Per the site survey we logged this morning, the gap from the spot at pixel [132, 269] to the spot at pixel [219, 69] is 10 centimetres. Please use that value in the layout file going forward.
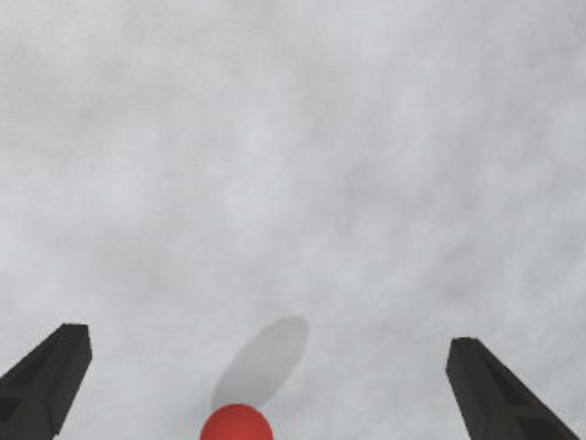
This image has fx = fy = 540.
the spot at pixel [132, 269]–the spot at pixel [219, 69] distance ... 10 centimetres
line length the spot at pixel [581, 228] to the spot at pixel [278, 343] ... 21 centimetres
